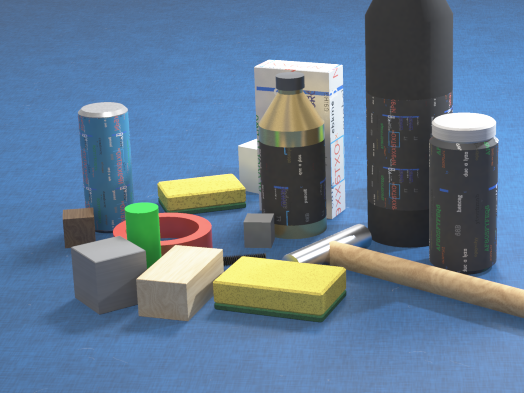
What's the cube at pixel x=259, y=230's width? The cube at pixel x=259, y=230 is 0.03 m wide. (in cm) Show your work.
Physical size ≈ 3.0 cm (given)
No estimate is needed, so the answer is 3.0 cm.
